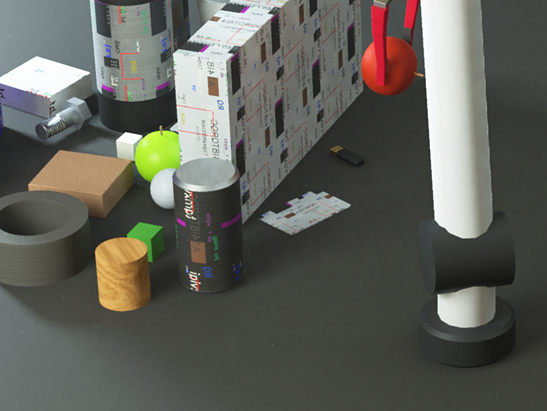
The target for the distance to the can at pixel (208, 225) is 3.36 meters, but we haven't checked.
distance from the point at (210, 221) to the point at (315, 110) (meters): 0.34
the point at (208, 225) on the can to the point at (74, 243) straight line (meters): 0.15
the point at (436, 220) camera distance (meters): 2.5
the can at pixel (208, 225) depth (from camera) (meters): 2.63
